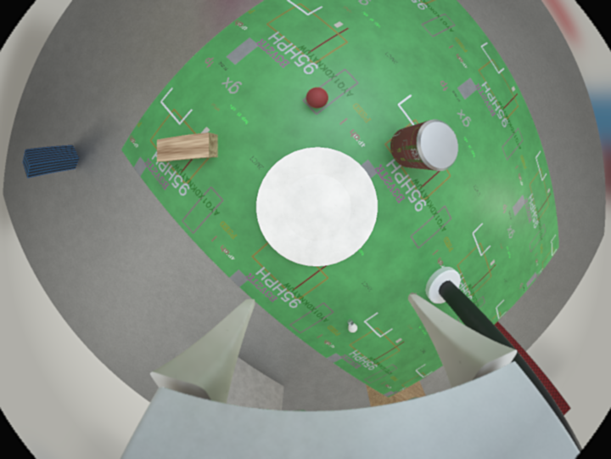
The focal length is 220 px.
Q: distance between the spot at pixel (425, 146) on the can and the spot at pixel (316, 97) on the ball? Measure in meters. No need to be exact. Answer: Just about 0.18 metres.
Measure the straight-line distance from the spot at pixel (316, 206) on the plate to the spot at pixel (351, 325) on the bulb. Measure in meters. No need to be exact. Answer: Around 0.27 metres.
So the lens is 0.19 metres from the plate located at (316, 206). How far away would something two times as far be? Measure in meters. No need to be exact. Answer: It works out to 0.38 metres.
